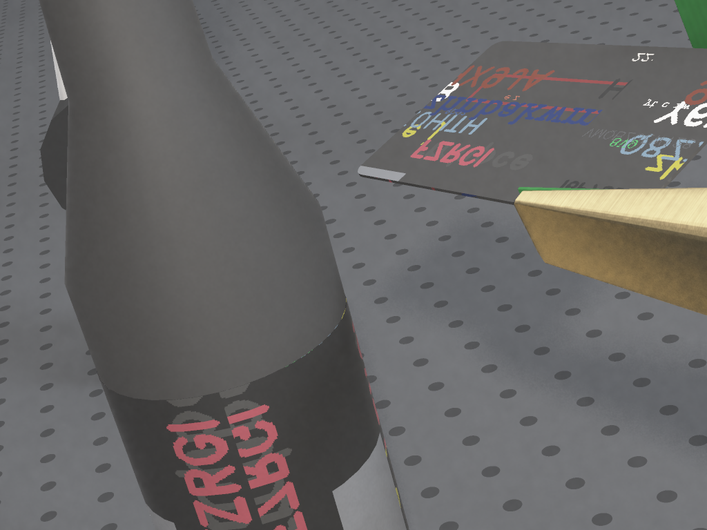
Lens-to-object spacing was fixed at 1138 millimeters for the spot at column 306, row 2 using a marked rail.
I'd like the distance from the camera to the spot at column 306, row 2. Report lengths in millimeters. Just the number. 1138
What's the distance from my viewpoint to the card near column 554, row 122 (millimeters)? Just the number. 279
